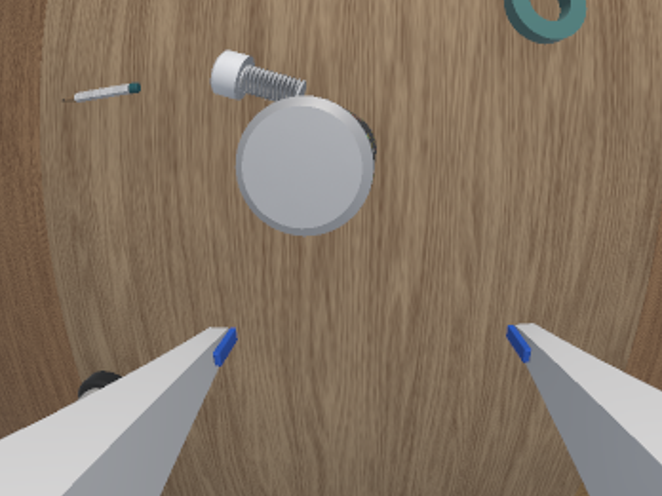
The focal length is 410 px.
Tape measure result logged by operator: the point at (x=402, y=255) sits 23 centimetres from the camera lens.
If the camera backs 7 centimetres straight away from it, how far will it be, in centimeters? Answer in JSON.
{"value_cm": 30}
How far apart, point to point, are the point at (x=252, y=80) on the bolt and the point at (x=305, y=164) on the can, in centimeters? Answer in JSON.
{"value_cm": 10.5}
